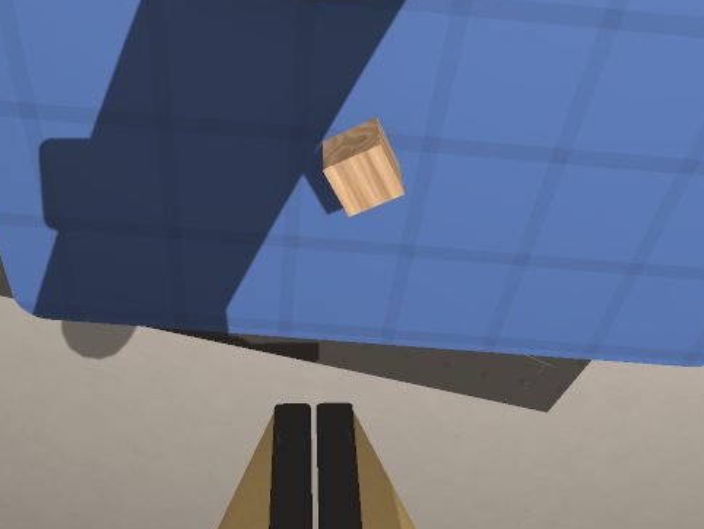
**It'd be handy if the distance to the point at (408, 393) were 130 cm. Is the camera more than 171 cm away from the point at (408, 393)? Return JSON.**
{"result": false}

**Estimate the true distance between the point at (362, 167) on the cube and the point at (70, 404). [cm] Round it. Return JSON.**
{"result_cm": 132}

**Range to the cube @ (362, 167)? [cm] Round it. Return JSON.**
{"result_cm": 22}

